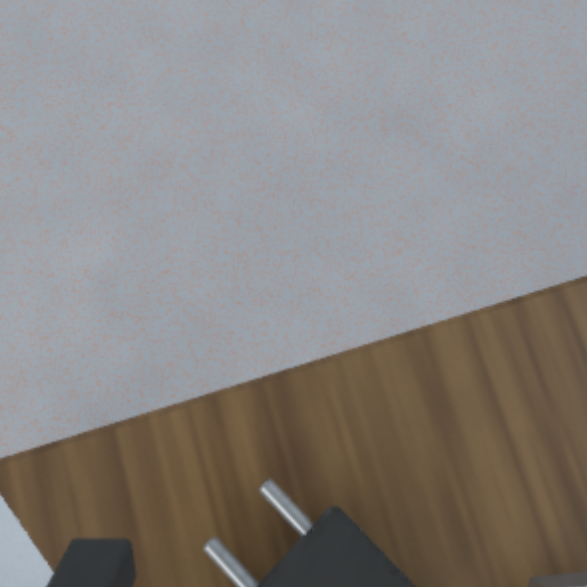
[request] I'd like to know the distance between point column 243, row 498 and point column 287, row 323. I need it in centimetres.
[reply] 93.3 centimeters
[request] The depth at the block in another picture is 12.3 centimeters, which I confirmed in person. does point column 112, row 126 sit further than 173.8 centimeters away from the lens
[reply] no
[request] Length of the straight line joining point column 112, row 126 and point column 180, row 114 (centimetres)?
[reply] 10.8 centimeters
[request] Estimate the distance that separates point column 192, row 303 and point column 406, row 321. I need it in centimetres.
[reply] 32.7 centimeters
